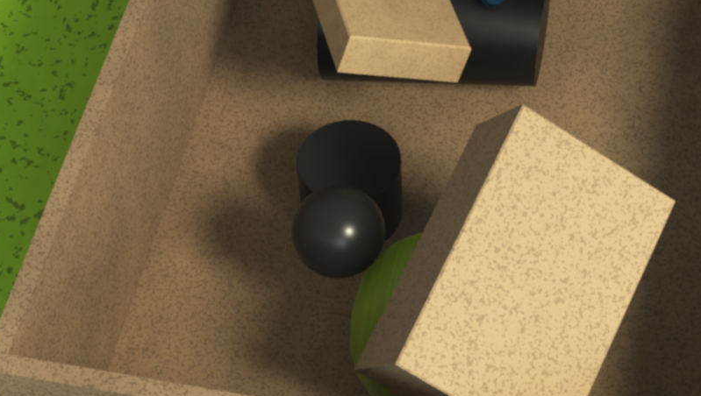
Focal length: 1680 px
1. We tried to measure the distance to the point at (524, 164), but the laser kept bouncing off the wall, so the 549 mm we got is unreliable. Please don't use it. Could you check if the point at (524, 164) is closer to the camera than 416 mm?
No
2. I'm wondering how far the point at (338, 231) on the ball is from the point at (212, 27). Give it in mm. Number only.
197
